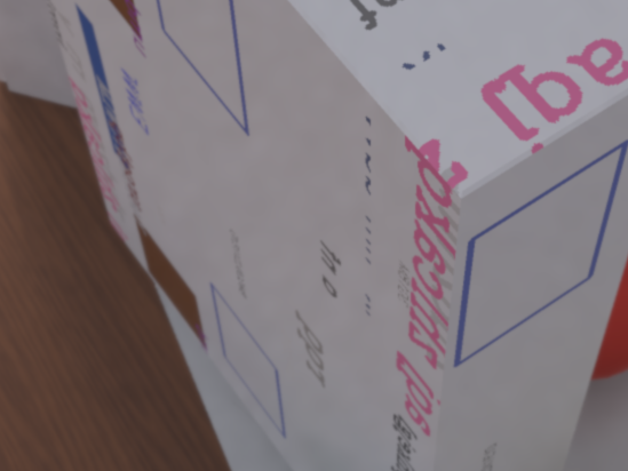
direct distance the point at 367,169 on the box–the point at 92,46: 7.1 inches
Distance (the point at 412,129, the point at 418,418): 4.4 inches
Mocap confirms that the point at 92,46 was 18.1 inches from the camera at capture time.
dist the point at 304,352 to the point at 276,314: 0.6 inches
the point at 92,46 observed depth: 18.1 inches
